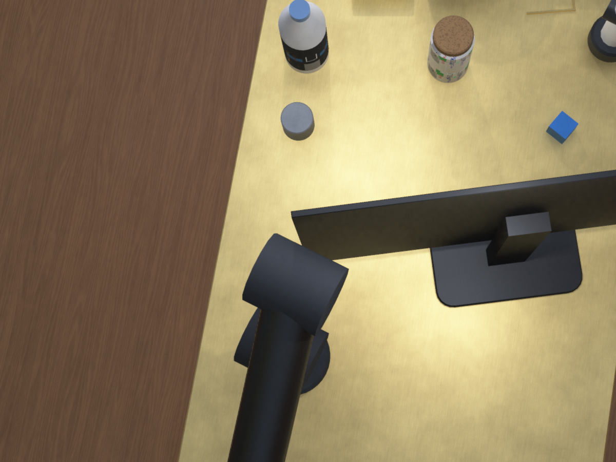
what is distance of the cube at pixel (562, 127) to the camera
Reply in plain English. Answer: The cube at pixel (562, 127) has a depth from the camera of 1.77 m.
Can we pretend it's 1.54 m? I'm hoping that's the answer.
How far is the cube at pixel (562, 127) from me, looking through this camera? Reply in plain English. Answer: The distance between the lens and the cube at pixel (562, 127) is 1.77 m.
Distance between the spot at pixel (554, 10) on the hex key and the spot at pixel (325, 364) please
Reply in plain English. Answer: The vector from the spot at pixel (554, 10) on the hex key to the spot at pixel (325, 364) has a length of 0.66 m.
